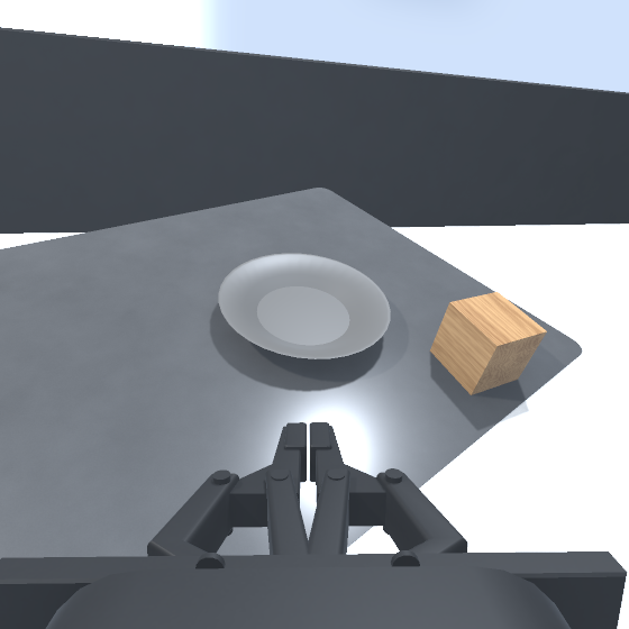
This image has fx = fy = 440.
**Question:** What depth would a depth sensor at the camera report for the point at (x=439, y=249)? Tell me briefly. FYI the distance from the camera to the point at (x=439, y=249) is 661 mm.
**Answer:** Seen from the camera, the point at (x=439, y=249) lies at a depth of 661 mm.

